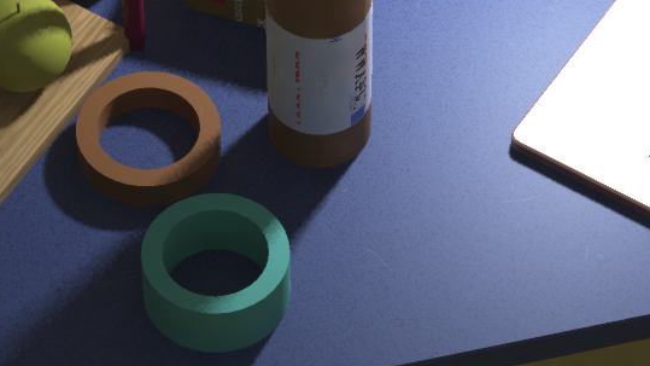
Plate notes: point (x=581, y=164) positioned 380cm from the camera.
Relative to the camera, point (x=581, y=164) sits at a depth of 380cm.
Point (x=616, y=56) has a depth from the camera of 388cm.
